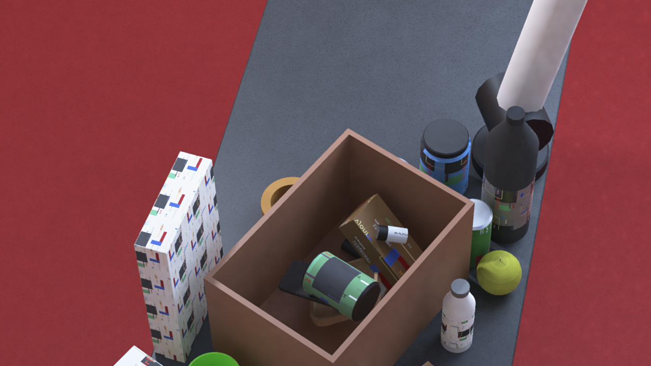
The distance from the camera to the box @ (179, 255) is 8.9 ft.
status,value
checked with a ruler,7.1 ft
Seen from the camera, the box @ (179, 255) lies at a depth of 7.1 ft.
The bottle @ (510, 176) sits 7.5 ft from the camera.
